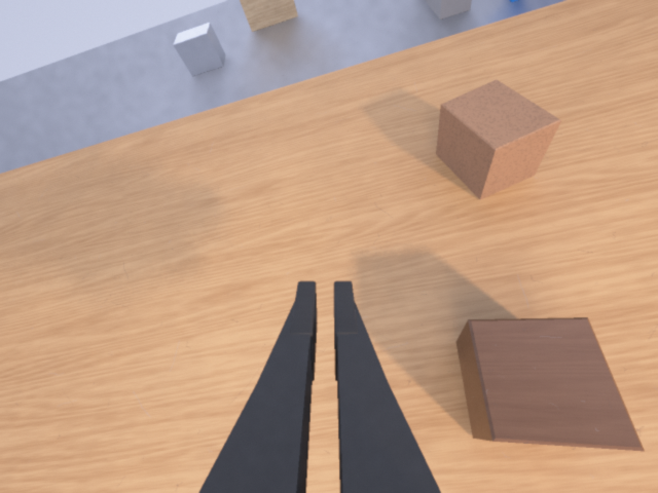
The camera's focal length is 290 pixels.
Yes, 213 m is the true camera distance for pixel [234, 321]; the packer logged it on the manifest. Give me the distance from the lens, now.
I think there's been a mix-up: it looks like 213 millimeters, not 213 m.
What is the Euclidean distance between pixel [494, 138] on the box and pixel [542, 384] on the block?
About 143 millimeters, straight-line.
